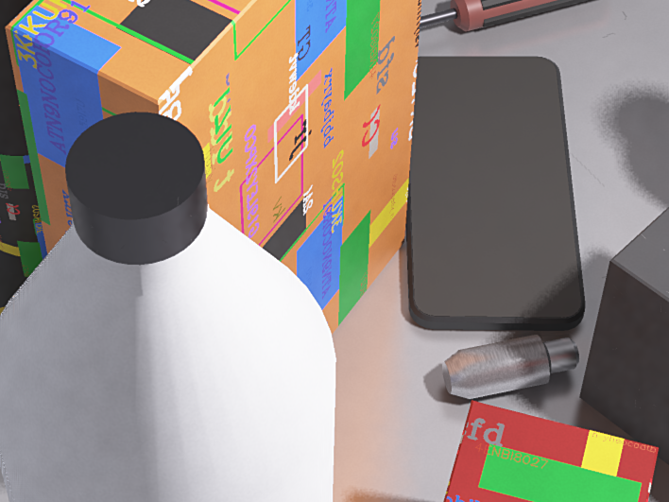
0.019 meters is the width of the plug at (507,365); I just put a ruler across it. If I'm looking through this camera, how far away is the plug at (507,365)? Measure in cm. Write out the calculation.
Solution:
Physical size = 1.9 cm (as stated)
Opposite edges: (506, 340), (515, 388)
Apparent size = √((515 − 506)² + (388 − 340)²) = 49 px
Focal length ≈ 1780 px
Depth = focal length × physical size ÷ apparent size = 1780 × 1.9 ÷ 49 = 69.0 cm
